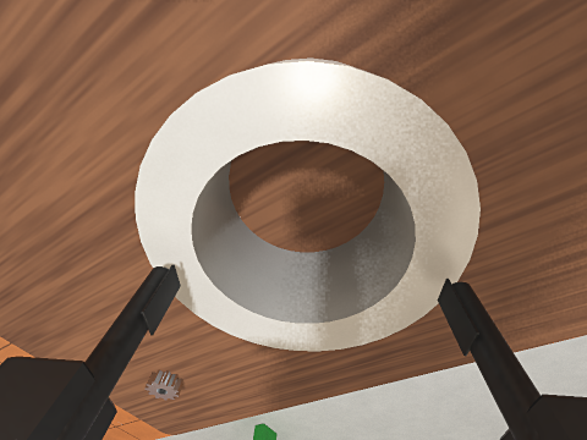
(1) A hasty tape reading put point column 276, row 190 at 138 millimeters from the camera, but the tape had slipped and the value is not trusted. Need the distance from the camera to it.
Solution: about 137 millimeters
